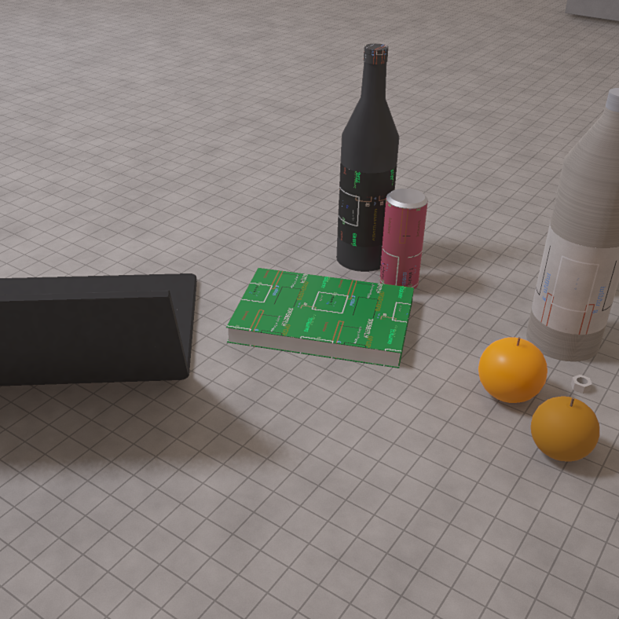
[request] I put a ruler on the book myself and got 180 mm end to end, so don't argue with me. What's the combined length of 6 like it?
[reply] 1080 mm
